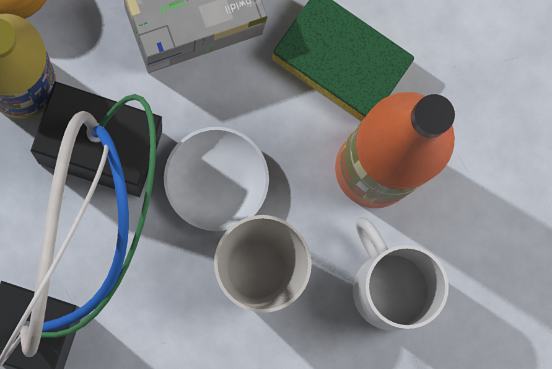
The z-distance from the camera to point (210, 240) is 1335 mm.
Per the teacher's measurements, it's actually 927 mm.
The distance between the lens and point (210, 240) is 927 mm.
